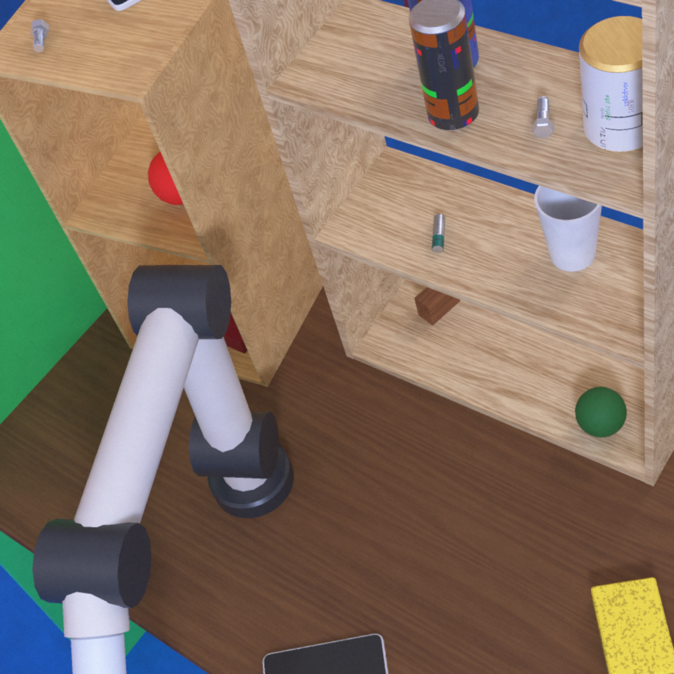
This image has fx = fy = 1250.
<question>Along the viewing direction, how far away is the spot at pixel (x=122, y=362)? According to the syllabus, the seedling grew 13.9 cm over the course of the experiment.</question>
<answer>183.4 cm</answer>
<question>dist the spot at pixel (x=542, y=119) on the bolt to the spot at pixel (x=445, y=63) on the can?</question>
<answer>11.5 cm</answer>
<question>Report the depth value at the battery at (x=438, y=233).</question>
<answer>149.8 cm</answer>
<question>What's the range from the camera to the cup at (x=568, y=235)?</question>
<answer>138 cm</answer>
